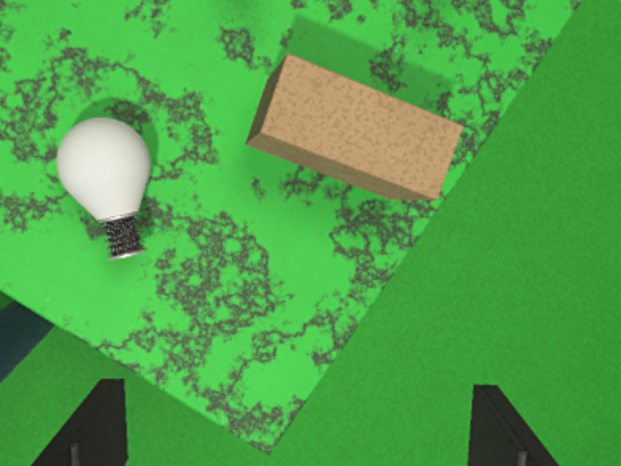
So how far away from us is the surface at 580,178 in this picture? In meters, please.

1.432 metres

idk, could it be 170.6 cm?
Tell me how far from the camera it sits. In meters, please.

1.432 metres

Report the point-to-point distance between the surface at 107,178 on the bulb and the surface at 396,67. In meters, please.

0.219 metres

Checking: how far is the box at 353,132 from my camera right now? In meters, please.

0.36 metres

